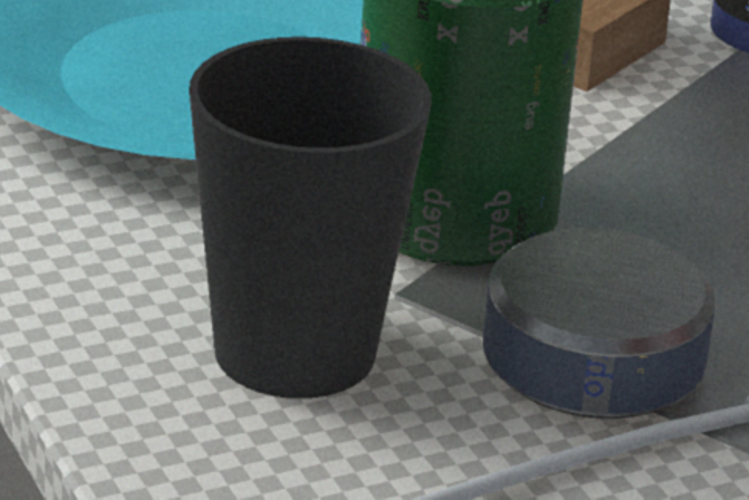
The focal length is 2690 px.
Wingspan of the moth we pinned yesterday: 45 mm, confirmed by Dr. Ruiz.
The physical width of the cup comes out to 73 mm.
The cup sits 930 mm from the camera.
